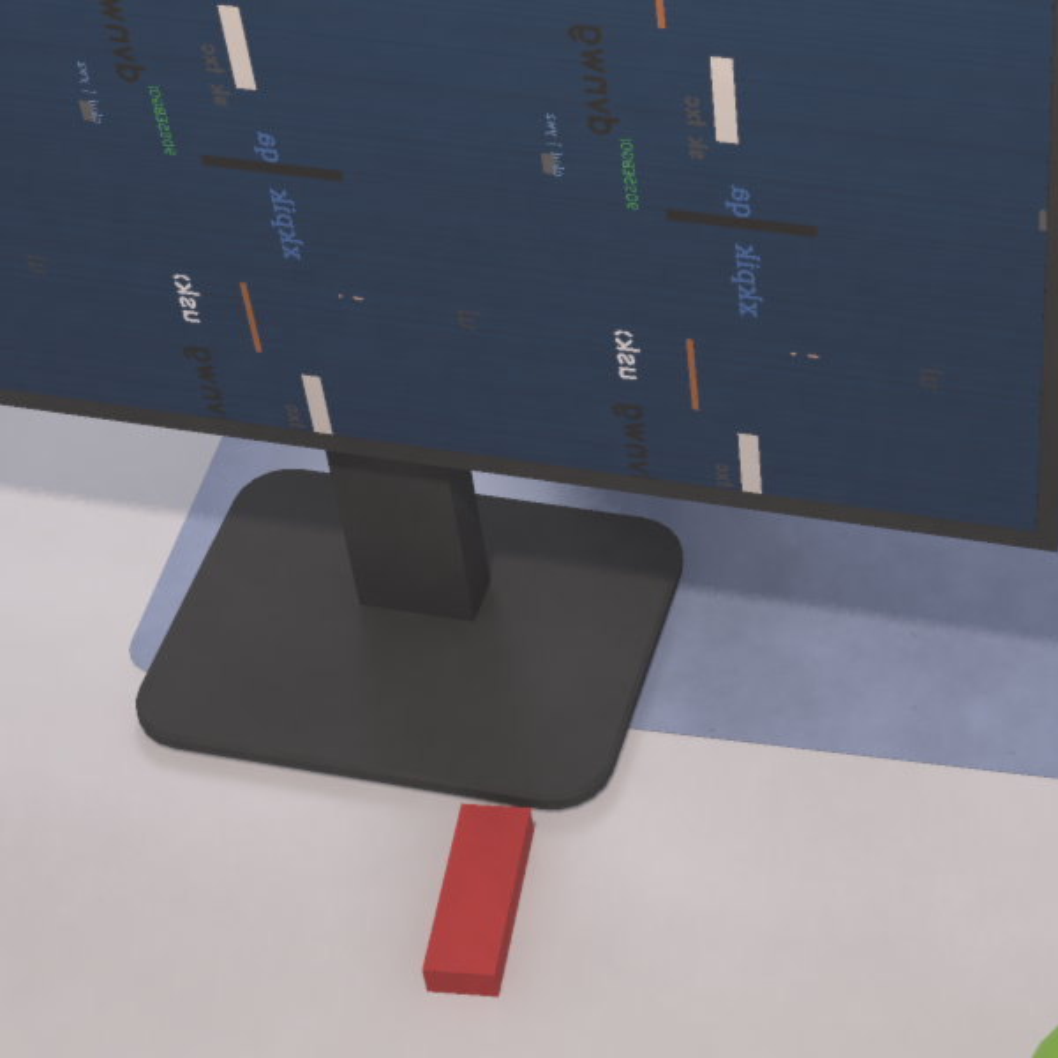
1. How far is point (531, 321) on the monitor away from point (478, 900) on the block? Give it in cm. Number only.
24.1
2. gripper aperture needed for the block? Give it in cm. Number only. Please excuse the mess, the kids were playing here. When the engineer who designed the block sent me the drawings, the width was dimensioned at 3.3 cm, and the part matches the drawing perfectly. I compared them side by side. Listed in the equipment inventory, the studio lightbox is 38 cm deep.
3.3
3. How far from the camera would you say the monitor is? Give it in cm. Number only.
111.6
